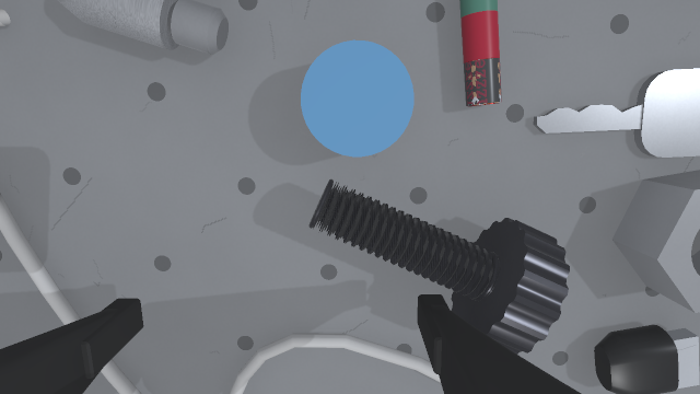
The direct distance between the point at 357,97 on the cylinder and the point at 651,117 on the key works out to 96 mm.
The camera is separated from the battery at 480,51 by 114 mm.
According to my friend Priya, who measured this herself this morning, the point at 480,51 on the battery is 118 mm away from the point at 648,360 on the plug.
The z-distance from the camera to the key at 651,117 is 128 mm.
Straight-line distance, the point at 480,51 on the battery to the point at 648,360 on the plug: 118 mm.
